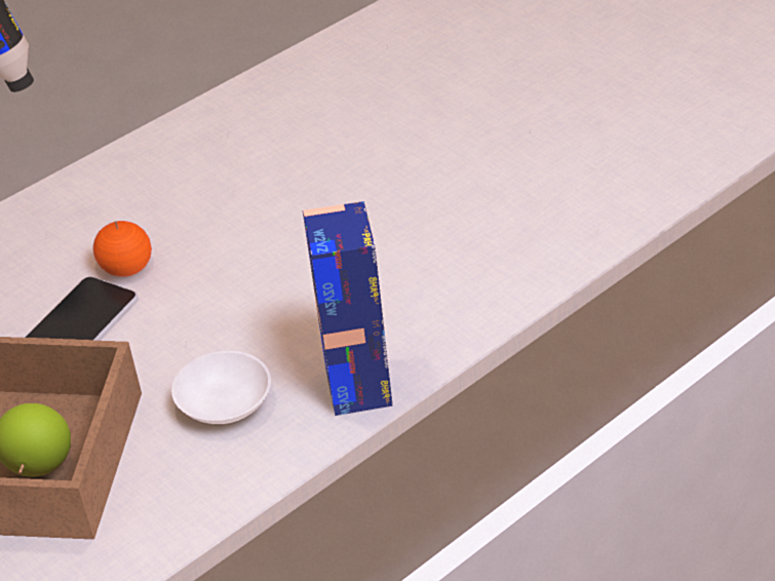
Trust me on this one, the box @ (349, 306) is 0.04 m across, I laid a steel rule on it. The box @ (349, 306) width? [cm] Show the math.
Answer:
Physical size ≈ 4.0 cm, as given
So the width is 4.0 cm.
